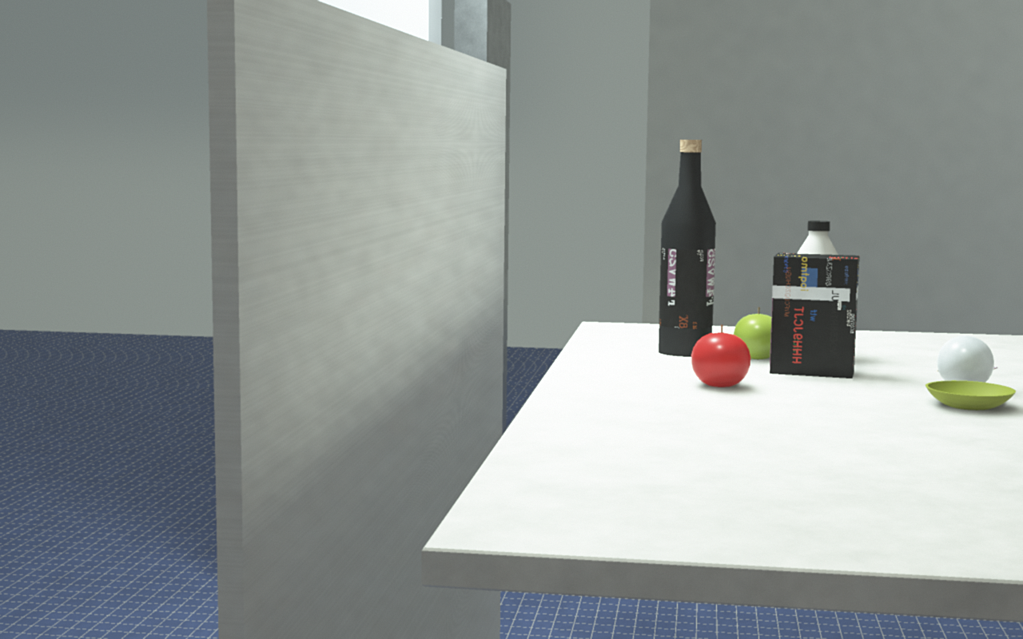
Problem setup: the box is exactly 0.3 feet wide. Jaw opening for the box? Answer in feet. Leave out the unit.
0.3

